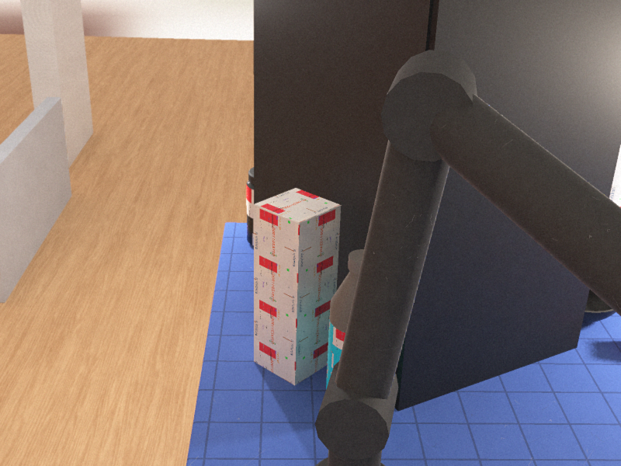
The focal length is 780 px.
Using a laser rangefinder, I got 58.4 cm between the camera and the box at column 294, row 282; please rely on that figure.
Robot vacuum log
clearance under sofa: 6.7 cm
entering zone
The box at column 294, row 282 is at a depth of 58.4 cm.
